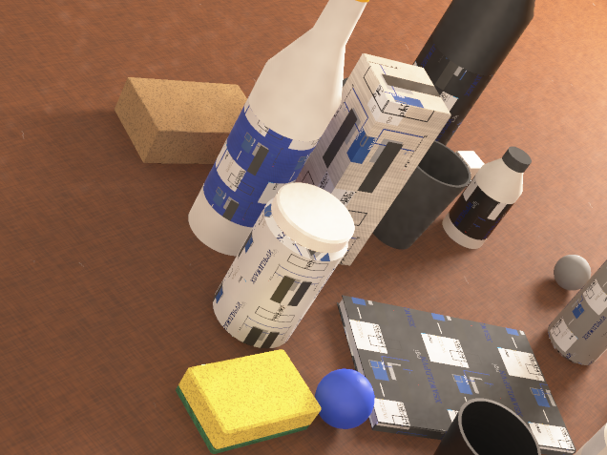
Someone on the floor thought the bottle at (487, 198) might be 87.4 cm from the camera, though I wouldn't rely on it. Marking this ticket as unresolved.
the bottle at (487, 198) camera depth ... 116.9 cm
